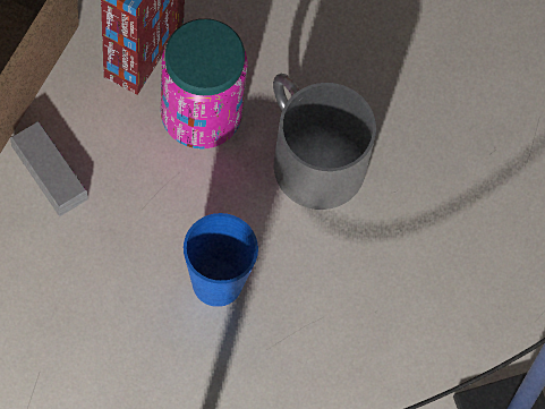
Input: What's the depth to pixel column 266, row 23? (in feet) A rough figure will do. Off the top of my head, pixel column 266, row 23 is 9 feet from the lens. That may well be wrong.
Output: approx. 7 feet
